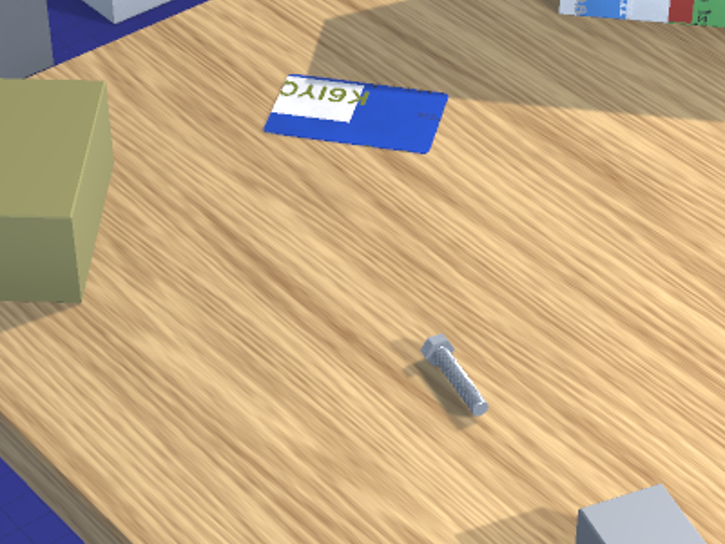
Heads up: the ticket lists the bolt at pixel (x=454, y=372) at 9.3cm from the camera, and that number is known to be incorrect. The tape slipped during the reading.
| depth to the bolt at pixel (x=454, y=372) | 91.3cm |
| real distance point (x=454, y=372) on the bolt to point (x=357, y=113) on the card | 21.3cm |
